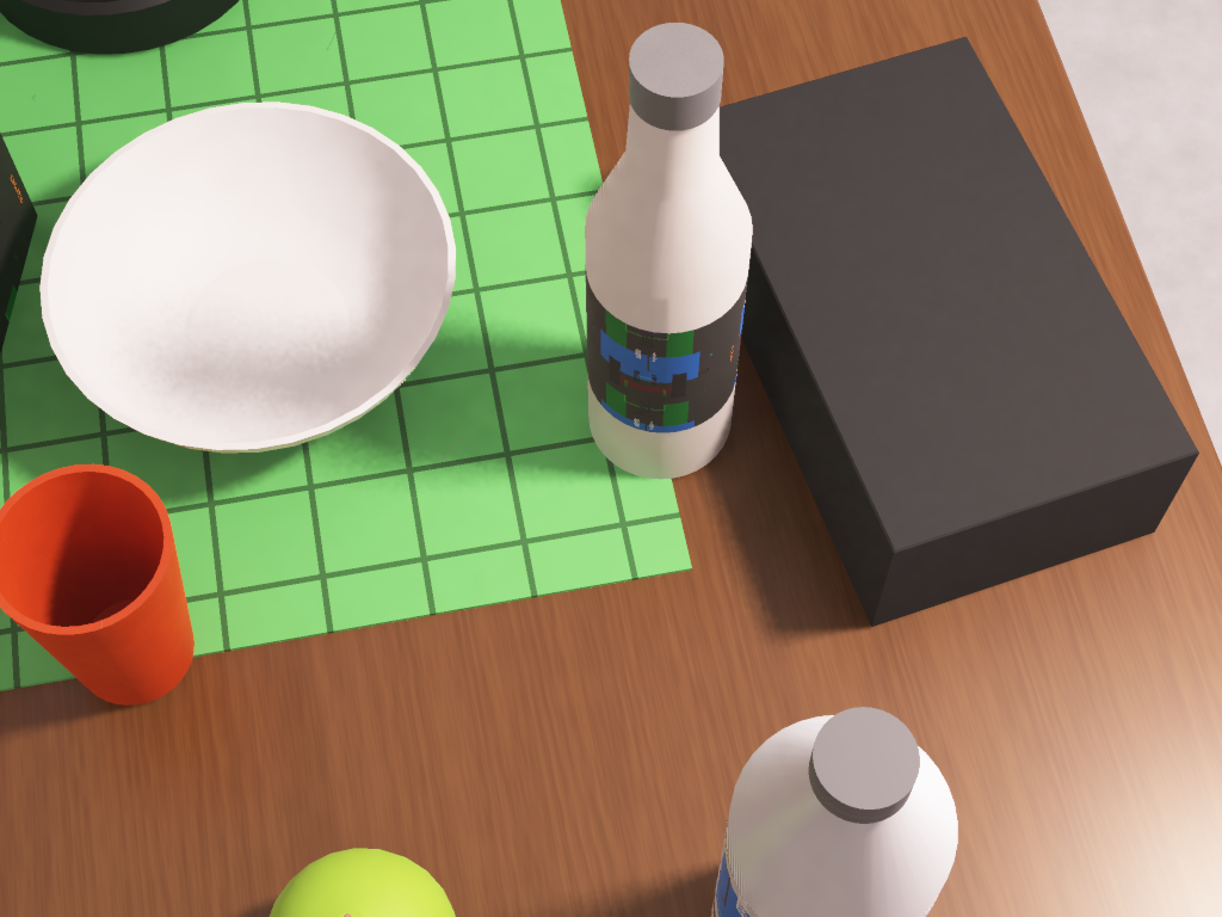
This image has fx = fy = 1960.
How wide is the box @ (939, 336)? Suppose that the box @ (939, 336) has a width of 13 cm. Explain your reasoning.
Physical size = 13.0 cm (given)
No estimate is needed, so the answer is 13.0 cm.
